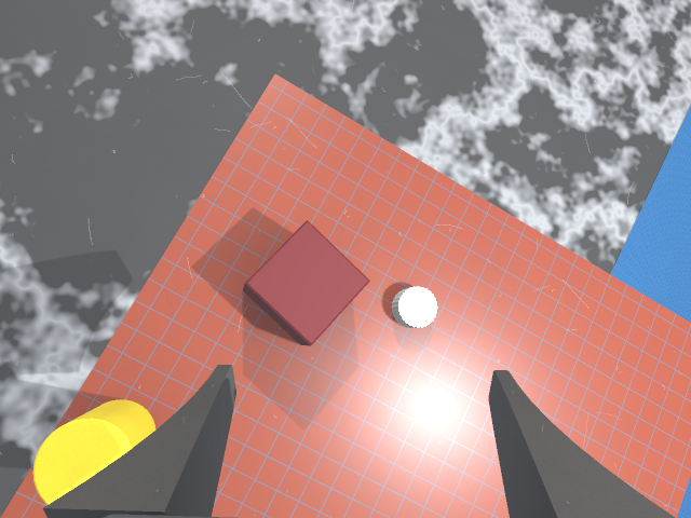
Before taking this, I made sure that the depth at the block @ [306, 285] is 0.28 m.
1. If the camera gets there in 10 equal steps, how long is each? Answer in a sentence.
That would be 0.028 m.
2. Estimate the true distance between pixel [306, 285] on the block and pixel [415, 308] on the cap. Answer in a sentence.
It comes to 0.079 m.
